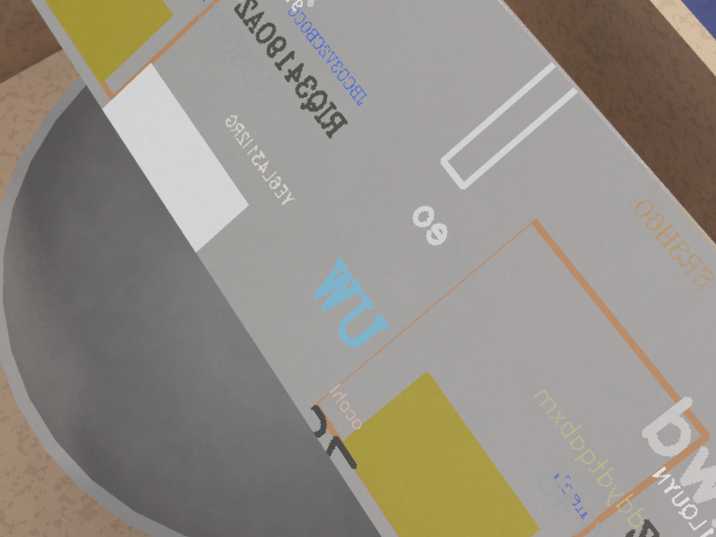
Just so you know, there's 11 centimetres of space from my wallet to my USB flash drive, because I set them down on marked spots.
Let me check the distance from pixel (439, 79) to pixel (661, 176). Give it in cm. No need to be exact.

approx 14 centimetres

